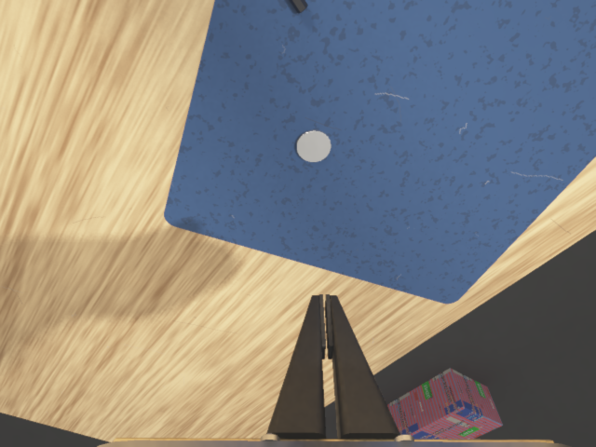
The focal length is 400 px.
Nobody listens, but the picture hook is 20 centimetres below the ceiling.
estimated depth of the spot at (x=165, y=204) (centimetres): 25
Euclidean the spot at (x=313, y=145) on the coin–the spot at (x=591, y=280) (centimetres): 180
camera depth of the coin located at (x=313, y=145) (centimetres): 23
